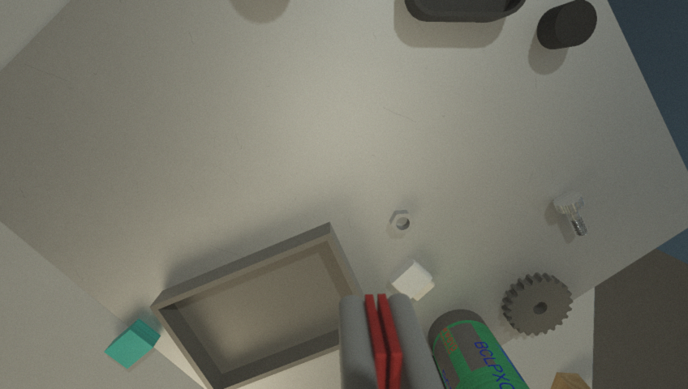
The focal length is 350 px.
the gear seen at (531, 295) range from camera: 29 centimeters
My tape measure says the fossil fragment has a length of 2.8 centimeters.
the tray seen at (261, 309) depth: 29 centimeters
